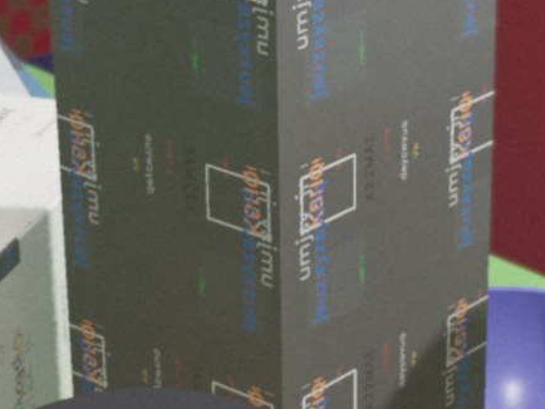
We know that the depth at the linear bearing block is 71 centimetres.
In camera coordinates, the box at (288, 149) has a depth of 50 centimetres.
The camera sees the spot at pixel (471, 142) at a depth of 55 centimetres.
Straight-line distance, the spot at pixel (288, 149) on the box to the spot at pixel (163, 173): 4 centimetres.
